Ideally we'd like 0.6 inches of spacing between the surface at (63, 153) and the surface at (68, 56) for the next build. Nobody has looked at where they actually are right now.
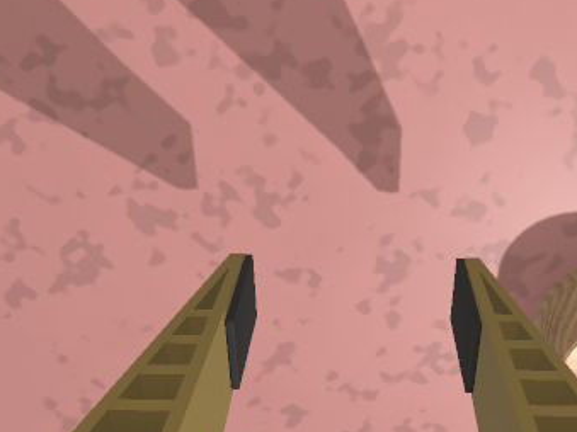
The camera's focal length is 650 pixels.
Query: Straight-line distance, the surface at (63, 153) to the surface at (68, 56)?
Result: Going straight from the surface at (63, 153) to the surface at (68, 56) covers 1 inch.
